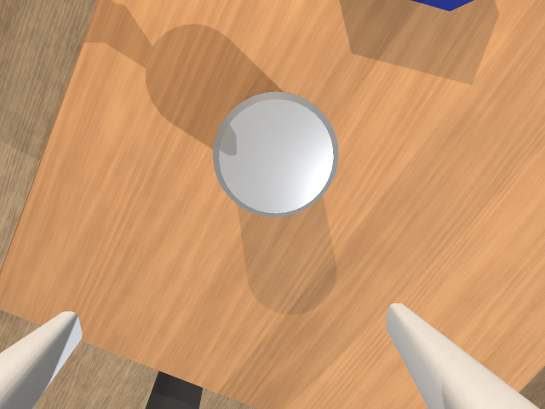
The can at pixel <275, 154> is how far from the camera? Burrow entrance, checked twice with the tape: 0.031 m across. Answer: Roughly 0.187 m.
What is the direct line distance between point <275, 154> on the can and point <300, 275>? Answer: Roughly 0.183 m.
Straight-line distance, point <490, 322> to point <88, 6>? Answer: Roughly 1.242 m.
